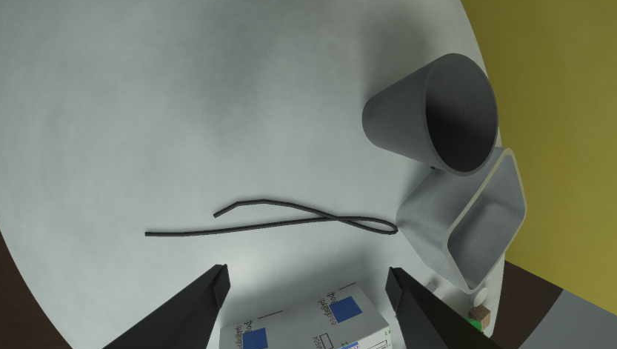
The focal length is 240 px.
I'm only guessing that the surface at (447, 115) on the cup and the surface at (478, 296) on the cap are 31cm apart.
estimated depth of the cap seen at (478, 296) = 33.5cm
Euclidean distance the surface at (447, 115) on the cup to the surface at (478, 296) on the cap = 35.8cm
